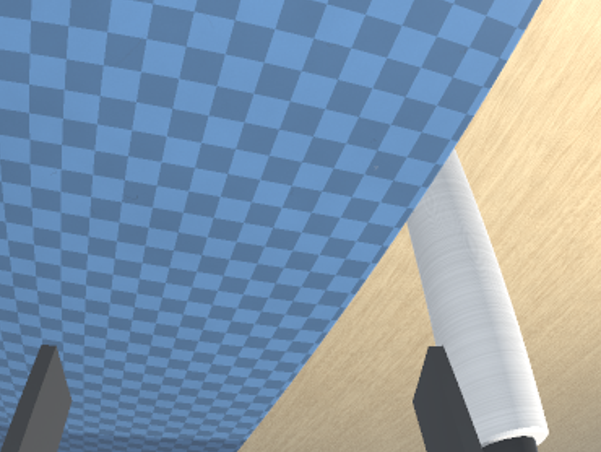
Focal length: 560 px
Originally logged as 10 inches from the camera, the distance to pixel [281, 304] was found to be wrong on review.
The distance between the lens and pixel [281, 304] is 11.6 inches.
